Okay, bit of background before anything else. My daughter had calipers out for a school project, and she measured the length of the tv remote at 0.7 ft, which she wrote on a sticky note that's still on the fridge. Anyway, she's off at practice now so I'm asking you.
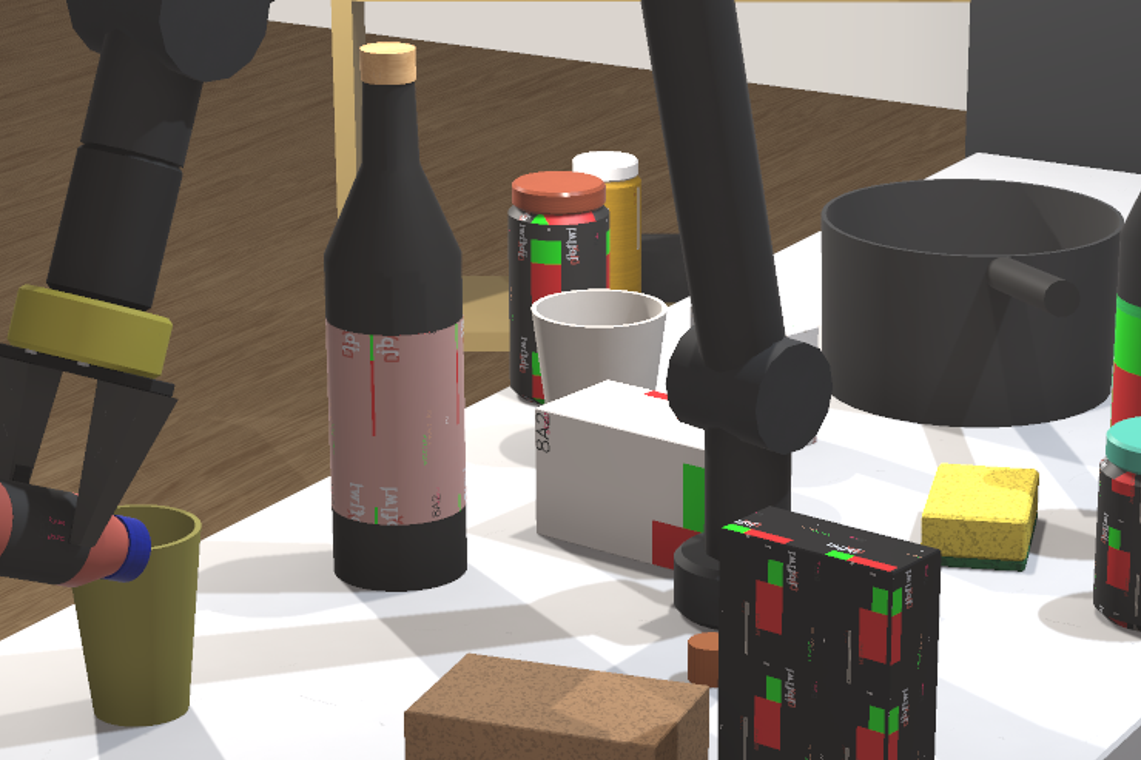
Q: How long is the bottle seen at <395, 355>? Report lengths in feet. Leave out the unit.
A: 1
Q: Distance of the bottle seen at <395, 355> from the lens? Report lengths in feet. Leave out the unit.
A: 6.2
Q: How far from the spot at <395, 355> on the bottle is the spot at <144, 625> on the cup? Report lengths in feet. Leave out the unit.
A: 0.8
